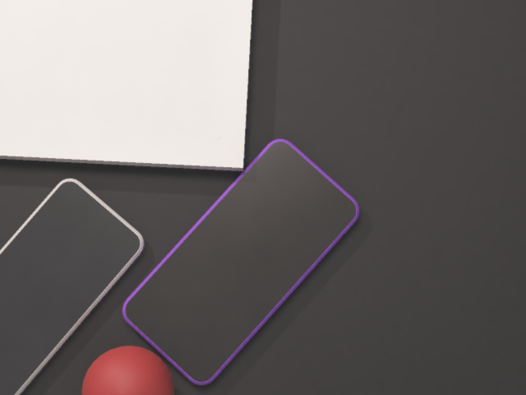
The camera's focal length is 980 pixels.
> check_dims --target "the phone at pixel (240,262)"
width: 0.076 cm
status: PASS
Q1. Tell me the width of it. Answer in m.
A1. 0.076 cm can't be right. It looks like about 0.076 m.

